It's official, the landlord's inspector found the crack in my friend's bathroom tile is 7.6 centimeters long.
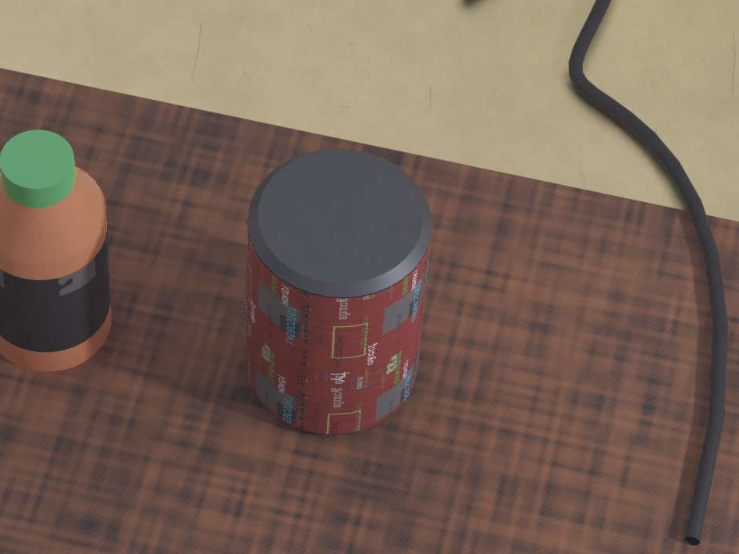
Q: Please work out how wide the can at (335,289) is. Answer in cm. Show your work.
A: Depth: about 118.0 cm
Edges: (245, 286), (425, 297)
Size in pixels = sqrt((425 - 245)^2 + (297 - 286)^2) = 180 px
Focal length: about 2910 px
Real size = depth * size in pixels / focal length = 118.0 * 180 / 2910 = 7.3 cm
